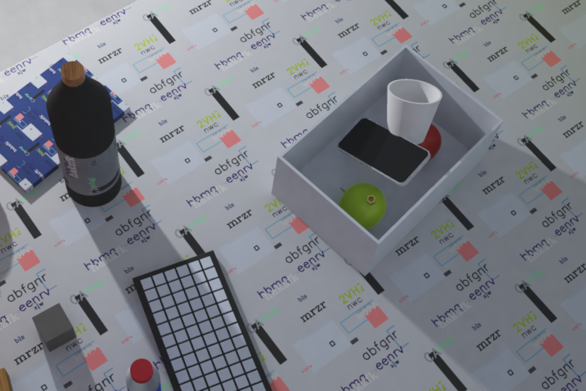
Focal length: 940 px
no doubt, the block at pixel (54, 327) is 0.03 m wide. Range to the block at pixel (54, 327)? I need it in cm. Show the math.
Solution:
Real size ≈ 3.0 cm (your figure)
Opposite edges: (40, 334), (68, 319)
Size in the image = √((68 - 40)² + (334 - 319)²) = 32 px
Distance from the camera = focal length · real size / size in the image = 940 · 3.0 / 32 = 88.1 cm
